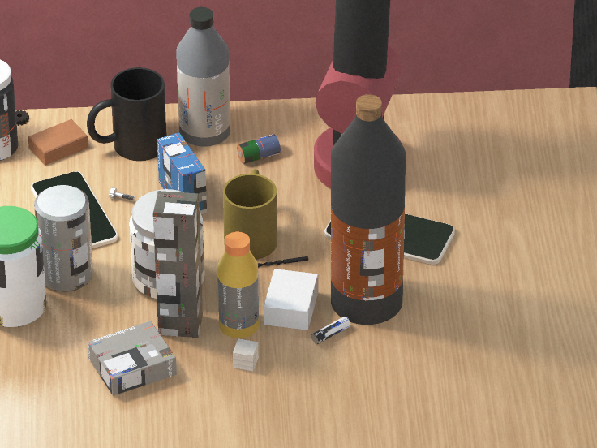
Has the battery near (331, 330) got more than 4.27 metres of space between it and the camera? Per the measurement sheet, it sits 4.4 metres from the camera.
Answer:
Yep.
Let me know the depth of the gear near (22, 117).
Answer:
Depth: 4.74 metres.
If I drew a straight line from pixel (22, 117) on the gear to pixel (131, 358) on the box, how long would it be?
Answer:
I get 0.54 metres.
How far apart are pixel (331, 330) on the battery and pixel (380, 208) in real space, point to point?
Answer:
0.2 metres
